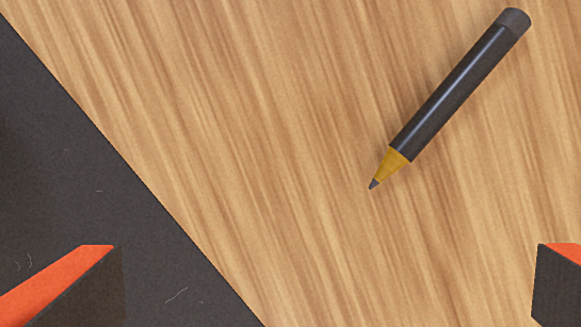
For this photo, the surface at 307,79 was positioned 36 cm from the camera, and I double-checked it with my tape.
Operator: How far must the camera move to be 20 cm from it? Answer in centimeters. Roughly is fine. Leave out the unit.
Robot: 16
